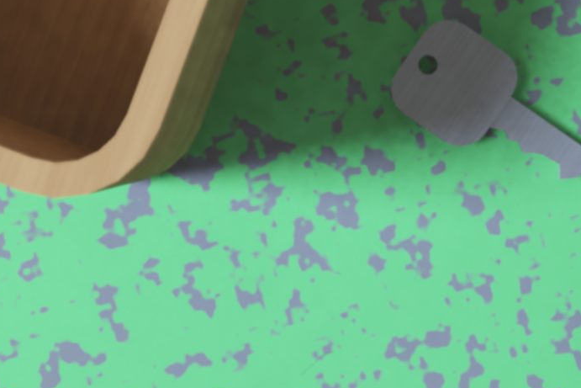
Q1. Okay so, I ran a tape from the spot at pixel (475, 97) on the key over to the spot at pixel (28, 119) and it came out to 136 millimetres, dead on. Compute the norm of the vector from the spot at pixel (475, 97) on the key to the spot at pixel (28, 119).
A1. 136 millimetres

